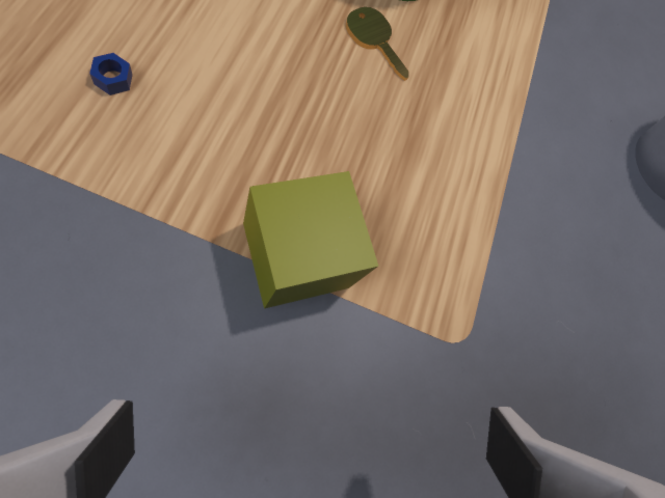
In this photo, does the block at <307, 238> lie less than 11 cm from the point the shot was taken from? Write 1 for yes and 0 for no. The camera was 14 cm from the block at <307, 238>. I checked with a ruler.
0
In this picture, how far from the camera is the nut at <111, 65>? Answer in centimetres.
17
